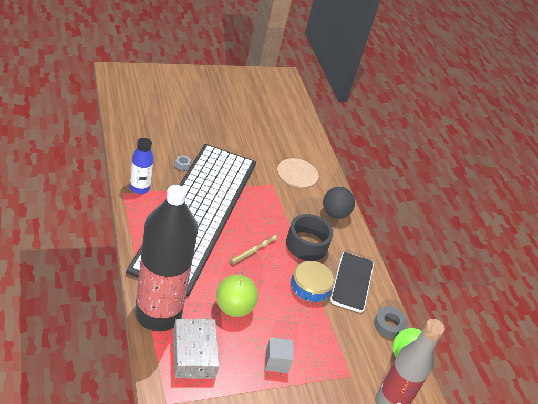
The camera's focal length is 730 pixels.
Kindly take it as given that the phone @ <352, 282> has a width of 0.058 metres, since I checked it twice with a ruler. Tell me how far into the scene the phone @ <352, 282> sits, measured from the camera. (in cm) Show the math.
True size ≈ 5.8 cm (given)
Edge pixels: (336, 278), (369, 286)
Size in pixels = sqrt((369 - 336)^2 + (286 - 278)^2) = 34 px
Depth = focal length * true size / size in pixels = 730 * 5.8 / 34 = 124.5 cm
